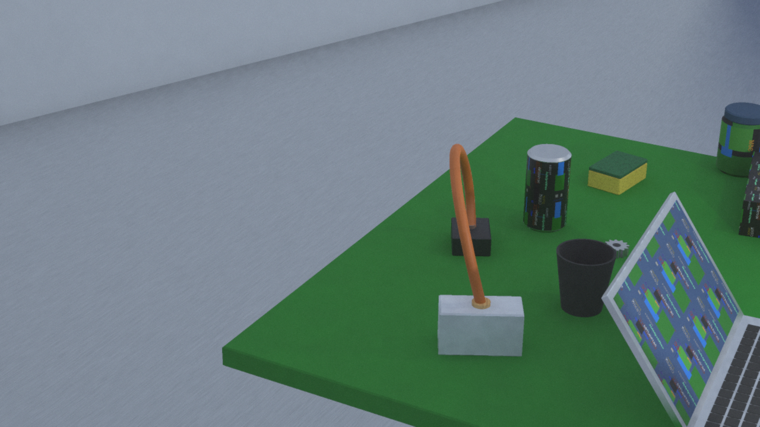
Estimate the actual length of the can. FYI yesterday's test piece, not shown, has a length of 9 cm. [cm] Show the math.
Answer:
Distance ≈ 193.9 cm
Edges: (543, 232), (550, 144)
Size in pixels = √((550 − 543)² + (232 − 144)²) = 88 px
Focal length ≈ 1280 px
Physical size = distance × size in pixels / focal length = 193.9 × 88 / 1280 = 13.3 cm
